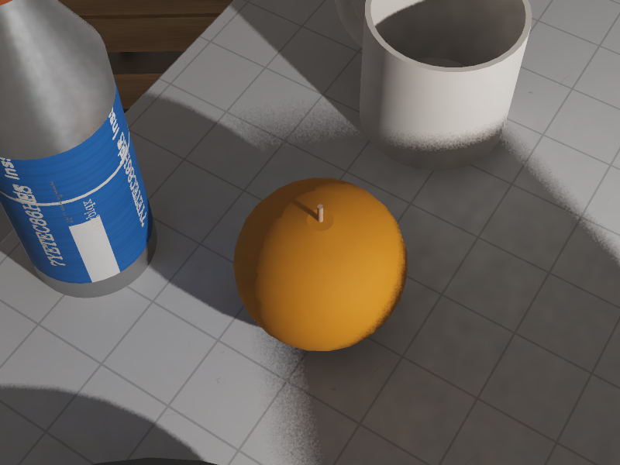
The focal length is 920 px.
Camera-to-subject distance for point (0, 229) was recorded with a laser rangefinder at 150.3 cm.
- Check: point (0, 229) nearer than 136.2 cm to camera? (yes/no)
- No
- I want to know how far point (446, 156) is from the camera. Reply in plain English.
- 49.3 cm from the camera.
